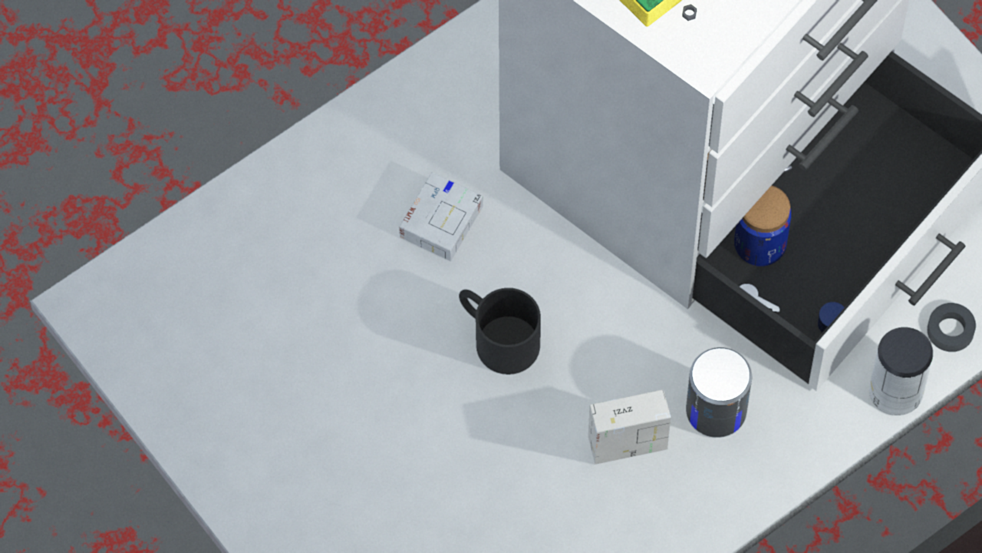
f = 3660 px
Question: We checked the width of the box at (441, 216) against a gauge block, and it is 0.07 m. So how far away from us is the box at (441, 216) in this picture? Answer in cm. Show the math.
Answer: Real size = 7.0 cm (your figure)
Edges: (414, 200), (467, 231)
Size in pixels = sqrt((467 - 414)^2 + (231 - 200)^2) = 61 px
Depth = focal length * real size / size in pixels = 3660 * 7.0 / 61 = 420.0 cm
